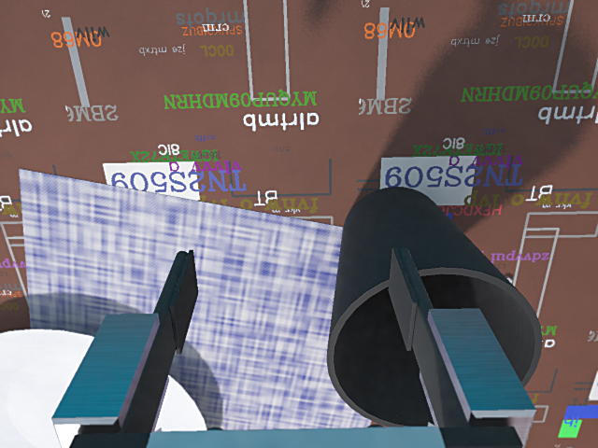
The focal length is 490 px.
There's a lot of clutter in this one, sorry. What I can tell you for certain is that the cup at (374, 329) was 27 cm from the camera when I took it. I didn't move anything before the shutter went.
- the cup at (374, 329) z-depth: 27 cm
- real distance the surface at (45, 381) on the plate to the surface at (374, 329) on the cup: 25 cm
